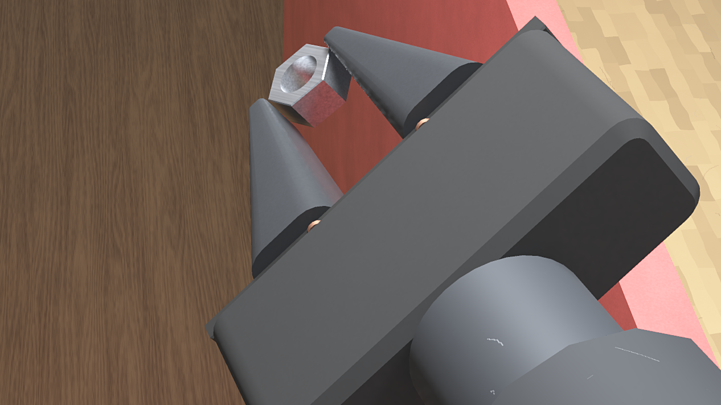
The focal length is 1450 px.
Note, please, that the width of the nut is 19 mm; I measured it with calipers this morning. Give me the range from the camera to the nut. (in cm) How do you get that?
Real size = 1.9 cm (your figure)
Opposite edges: (280, 111), (339, 61)
Size in pixels = sqrt((339 - 280)^2 + (111 - 61)^2) = 77 px
Depth = focal length * real size / size in pixels = 1450 * 1.9 / 77 = 35.8 cm
